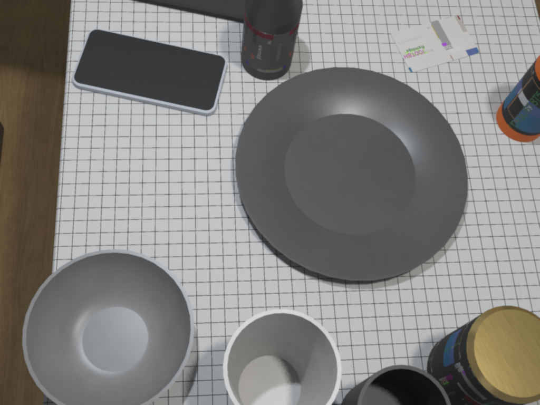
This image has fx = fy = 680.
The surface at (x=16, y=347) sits 127.9 cm from the camera.
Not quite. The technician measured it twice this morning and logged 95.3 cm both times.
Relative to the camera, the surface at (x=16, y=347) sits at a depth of 95.3 cm.
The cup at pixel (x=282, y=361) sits 44.7 cm from the camera.
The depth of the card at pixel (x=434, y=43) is 55.9 cm.
